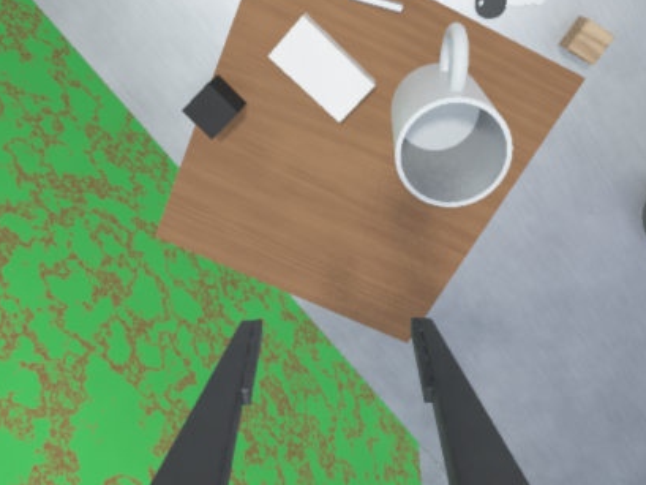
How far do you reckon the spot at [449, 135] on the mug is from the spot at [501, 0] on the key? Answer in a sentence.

The direct distance between the spot at [449, 135] on the mug and the spot at [501, 0] on the key works out to 4.2 inches.

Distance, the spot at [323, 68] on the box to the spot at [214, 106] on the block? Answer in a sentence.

The vector from the spot at [323, 68] on the box to the spot at [214, 106] on the block has a length of 3.5 inches.

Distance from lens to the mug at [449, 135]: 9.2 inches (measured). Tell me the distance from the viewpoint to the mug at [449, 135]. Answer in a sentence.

The range from the camera to the mug at [449, 135] is 9.2 inches.

